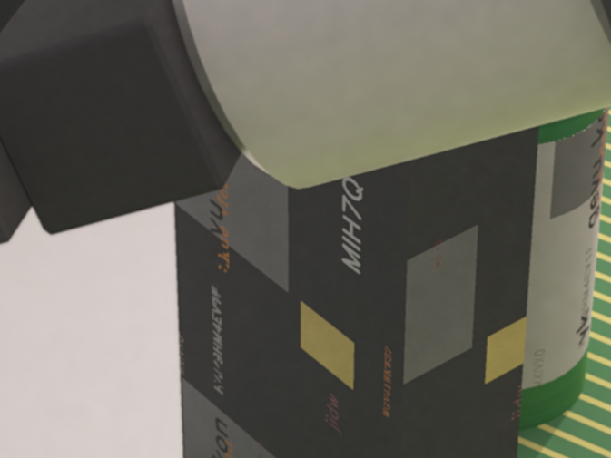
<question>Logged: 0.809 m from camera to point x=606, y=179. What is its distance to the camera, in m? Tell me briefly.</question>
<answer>Measured from the camera, point x=606, y=179 is 0.809 m away.</answer>
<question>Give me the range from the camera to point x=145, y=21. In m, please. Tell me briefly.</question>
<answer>Point x=145, y=21 sits 0.427 m from the camera.</answer>
